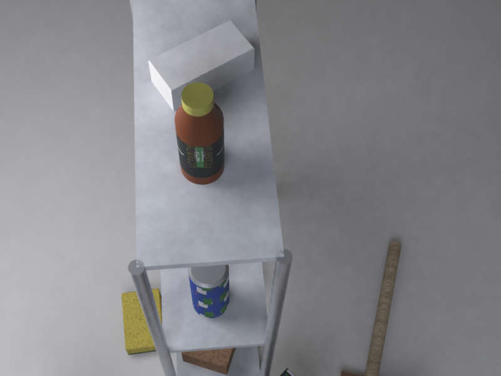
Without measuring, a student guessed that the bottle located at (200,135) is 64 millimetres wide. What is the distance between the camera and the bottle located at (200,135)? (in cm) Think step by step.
Actual span ≈ 4.6 cm
Edge pixels: (176, 133), (224, 132)
Apparent span = √((224 - 176)² + (133 - 132)²) = 48 px
Focal length ≈ 720 px
Depth = focal length × actual span / apparent span = 720 × 4.6 / 48 = 69.0 cm
